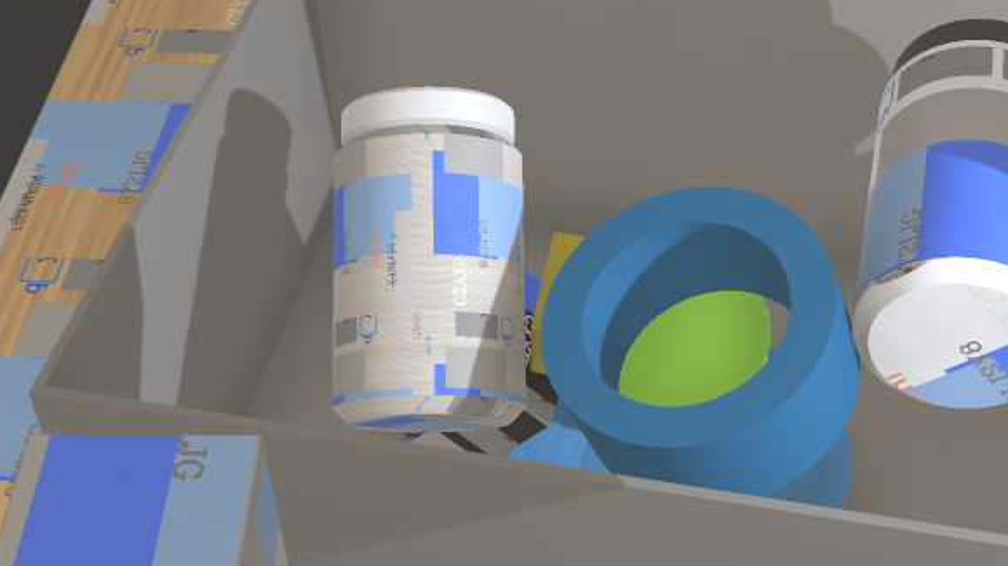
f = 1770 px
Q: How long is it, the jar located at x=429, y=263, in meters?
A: 0.133 meters.
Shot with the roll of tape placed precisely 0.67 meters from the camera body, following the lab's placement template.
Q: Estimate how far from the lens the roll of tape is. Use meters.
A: 0.67 meters.
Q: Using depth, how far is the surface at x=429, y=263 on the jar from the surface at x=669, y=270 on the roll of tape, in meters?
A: 0.091 meters.
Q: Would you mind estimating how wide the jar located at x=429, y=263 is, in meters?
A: 0.073 meters.
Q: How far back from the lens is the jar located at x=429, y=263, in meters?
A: 0.661 meters.
